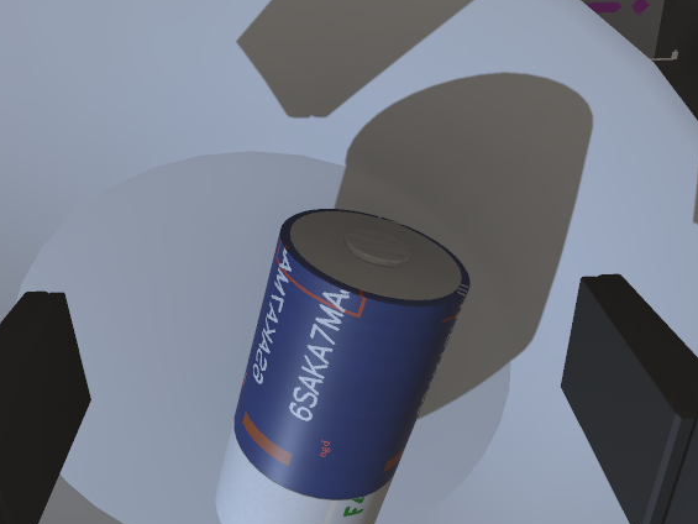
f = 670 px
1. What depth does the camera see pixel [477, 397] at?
It's roughly 150 millimeters from the lens.
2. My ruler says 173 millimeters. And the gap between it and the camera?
That's 173 millimeters.
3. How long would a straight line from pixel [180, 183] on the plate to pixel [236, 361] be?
It comes to 47 millimeters.
